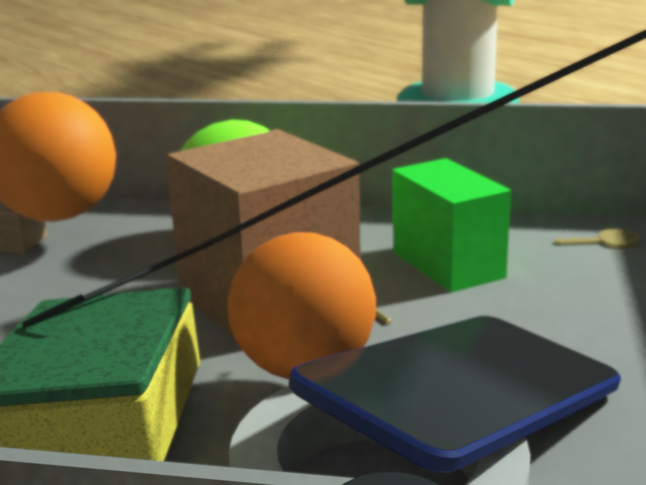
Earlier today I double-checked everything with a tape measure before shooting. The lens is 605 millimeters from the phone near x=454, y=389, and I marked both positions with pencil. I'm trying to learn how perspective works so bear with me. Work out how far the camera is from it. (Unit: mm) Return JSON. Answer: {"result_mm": 605}
